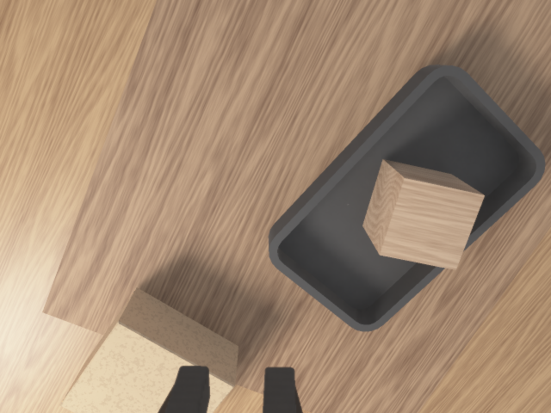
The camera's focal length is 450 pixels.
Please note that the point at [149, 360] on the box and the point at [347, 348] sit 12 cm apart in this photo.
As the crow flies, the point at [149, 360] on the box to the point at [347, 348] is 12 cm.
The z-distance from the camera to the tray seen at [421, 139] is 23.8 cm.
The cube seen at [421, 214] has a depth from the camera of 21 cm.
